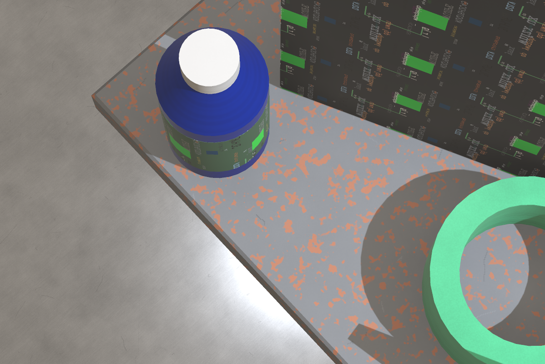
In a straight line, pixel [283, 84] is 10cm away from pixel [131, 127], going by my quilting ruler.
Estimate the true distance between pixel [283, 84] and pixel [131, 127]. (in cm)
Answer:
10cm.
